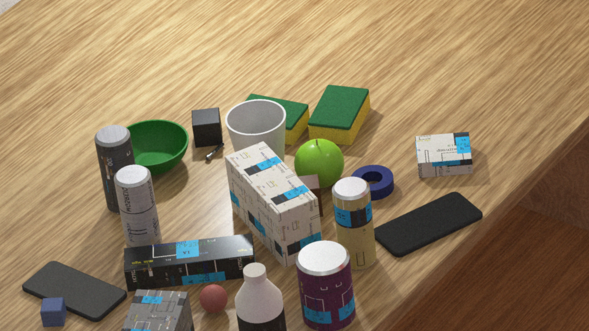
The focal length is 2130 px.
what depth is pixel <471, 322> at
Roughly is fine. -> 3.9 metres
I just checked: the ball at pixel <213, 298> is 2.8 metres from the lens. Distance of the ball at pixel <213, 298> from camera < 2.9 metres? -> yes
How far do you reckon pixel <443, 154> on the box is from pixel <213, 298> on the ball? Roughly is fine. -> 0.4 metres
